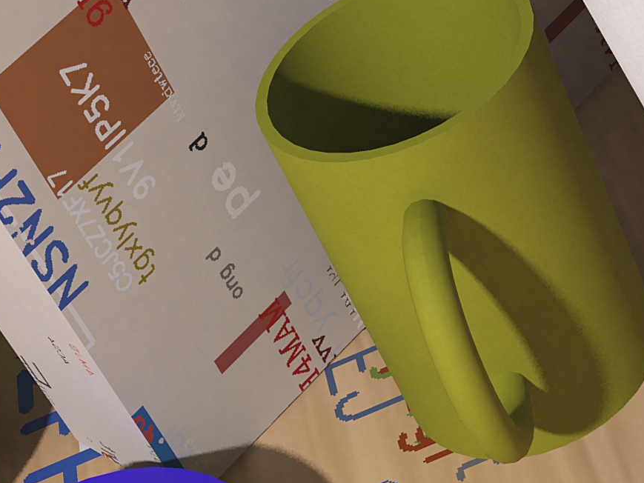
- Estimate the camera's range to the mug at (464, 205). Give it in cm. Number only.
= 45.7
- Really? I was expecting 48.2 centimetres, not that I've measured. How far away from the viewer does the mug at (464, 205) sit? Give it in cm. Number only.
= 45.7
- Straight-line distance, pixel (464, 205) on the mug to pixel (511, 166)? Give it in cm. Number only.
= 1.4
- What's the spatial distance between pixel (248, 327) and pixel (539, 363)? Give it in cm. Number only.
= 8.7
